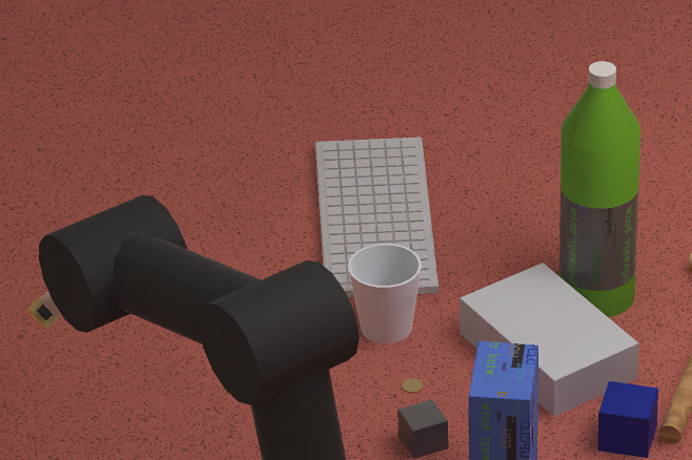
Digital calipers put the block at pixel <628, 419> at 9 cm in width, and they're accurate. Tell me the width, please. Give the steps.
Real size = 9.0 cm, as given
There's nothing to calculate: the width is 9.0 cm.
